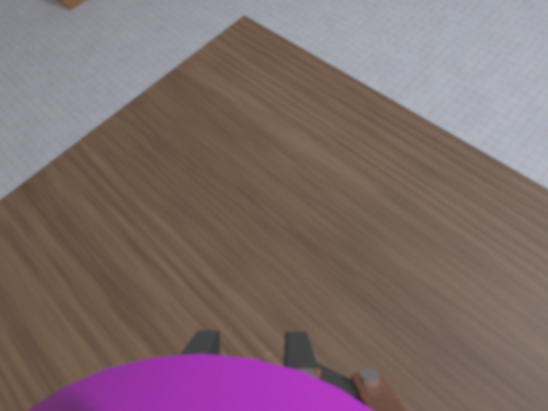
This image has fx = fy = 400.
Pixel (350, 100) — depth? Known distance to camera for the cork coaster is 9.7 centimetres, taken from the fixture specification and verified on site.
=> Roughly 36 centimetres.
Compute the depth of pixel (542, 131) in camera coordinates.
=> Roughly 105.1 centimetres.
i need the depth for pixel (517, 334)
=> Roughly 25 centimetres.
